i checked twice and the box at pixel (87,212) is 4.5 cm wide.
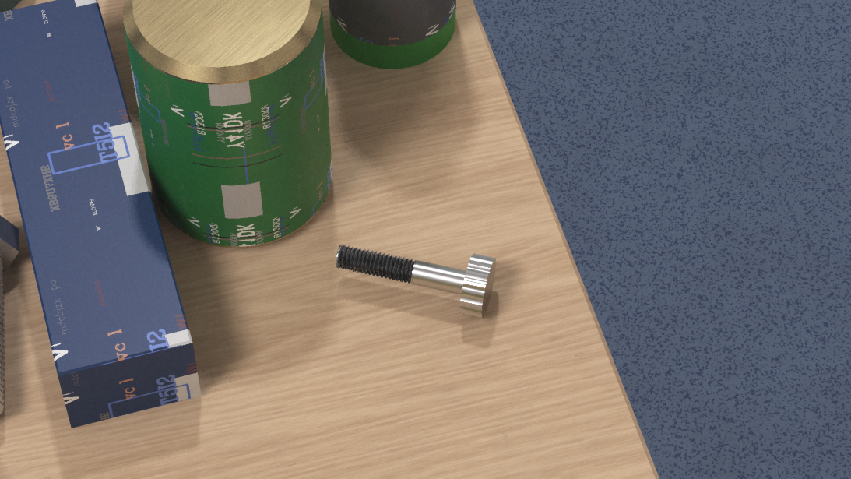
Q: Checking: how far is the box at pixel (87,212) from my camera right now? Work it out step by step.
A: Actual size = 4.5 cm, as given
Edges: (22, 223), (149, 191)
Size in pixels = sqrt((149 - 22)**2 + (223 - 191)**2) = 131 px
Focal length ~ 2140 px
Depth = focal length * actual size / size in pixels = 2140 * 4.5 / 131 = 73.5 cm
